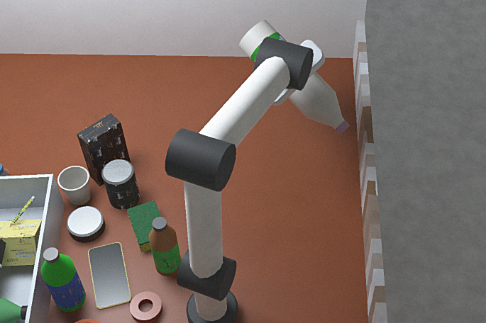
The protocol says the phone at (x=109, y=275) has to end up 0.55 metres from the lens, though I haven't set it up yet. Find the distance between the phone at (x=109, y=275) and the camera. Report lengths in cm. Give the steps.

Real size ≈ 7.6 cm
Edges: (92, 279), (126, 272)
Size in pixels = √((126 - 92)² + (279 - 272)²) = 35 px
Focal length ≈ 750 px
Distance from the camera = focal length · real size / size in pixels = 750 · 7.6 / 35 = 162.9 cm
